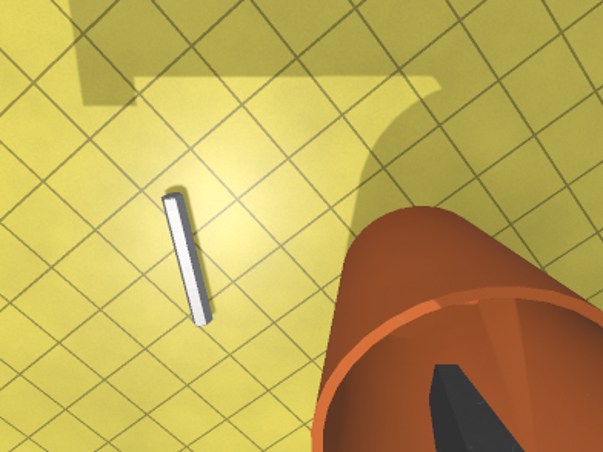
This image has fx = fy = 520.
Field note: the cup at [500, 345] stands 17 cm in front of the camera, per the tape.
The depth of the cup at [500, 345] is 17 cm.
